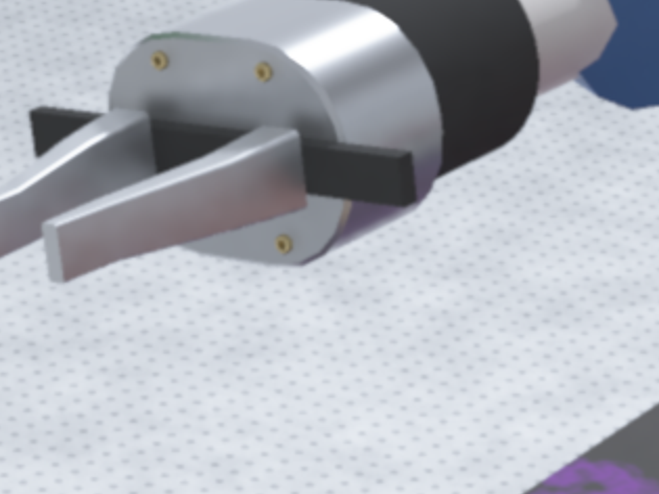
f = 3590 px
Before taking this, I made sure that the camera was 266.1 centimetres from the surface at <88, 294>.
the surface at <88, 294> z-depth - 266.1 centimetres
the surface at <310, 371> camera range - 255.2 centimetres
